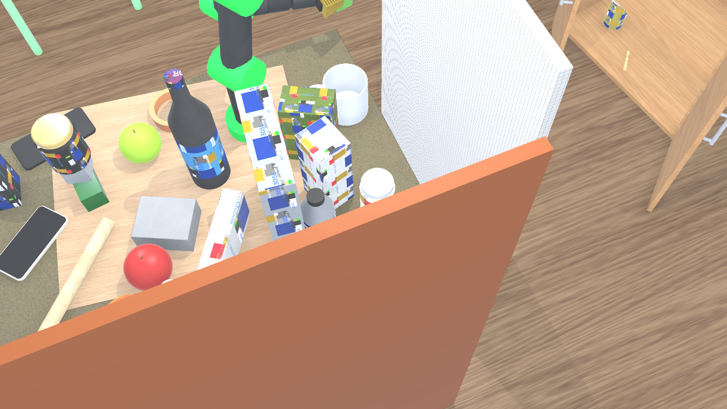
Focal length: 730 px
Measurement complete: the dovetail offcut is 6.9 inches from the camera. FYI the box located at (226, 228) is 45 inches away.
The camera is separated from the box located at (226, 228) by 45 inches.
